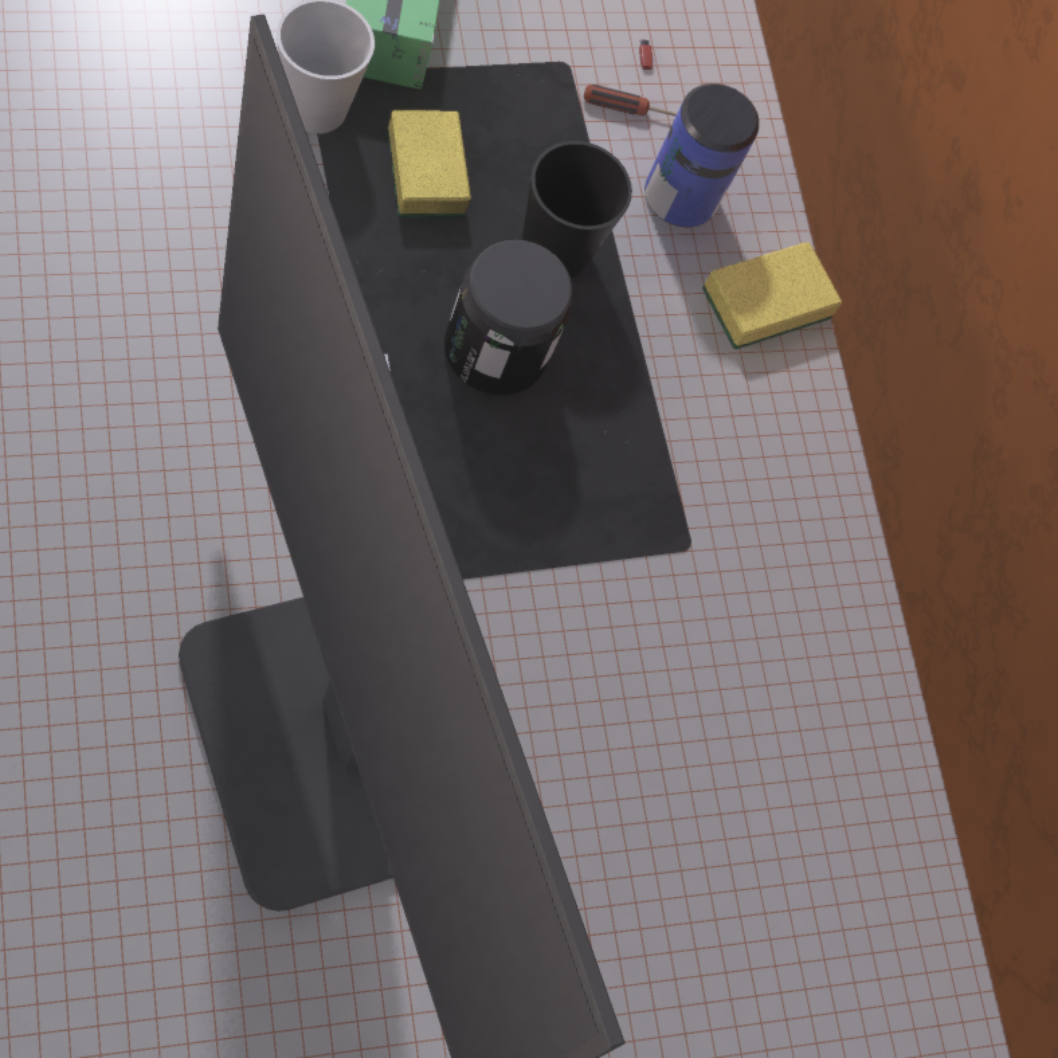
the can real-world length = 128 mm
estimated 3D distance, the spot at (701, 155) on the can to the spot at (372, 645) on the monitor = 586 mm
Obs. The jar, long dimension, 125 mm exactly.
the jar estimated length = 125 mm
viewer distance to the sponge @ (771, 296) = 1558 mm
